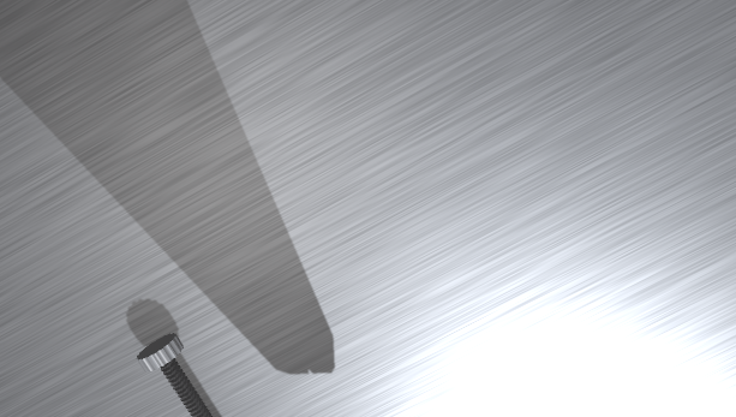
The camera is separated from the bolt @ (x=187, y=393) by 11.1 cm.
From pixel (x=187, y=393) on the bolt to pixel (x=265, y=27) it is 5.9 cm.
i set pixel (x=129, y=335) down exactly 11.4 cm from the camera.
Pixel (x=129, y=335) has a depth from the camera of 11.4 cm.
